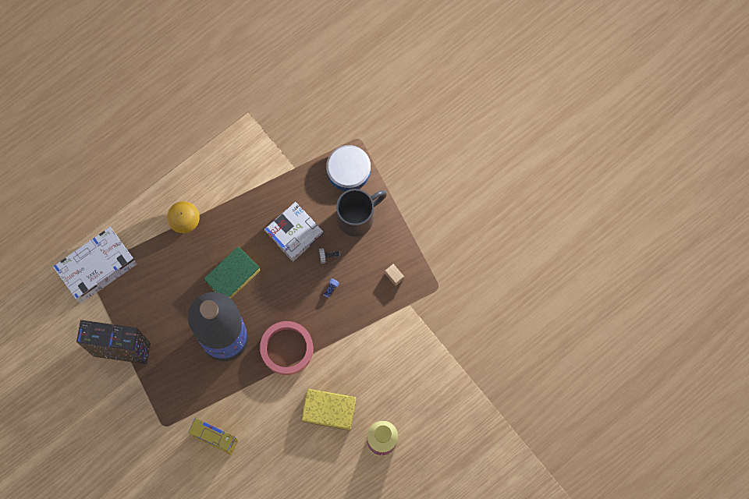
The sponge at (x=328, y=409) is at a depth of 273 centimeters.
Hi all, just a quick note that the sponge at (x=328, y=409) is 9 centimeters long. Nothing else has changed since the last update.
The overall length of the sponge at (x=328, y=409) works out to 9 centimeters.
